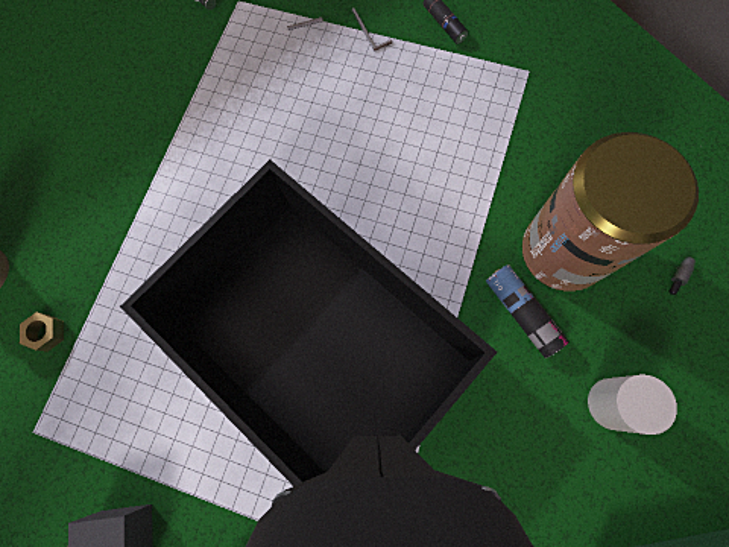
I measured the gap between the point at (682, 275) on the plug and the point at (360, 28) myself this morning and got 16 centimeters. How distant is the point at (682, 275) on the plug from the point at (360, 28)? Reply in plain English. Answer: The answer is 16 centimeters.
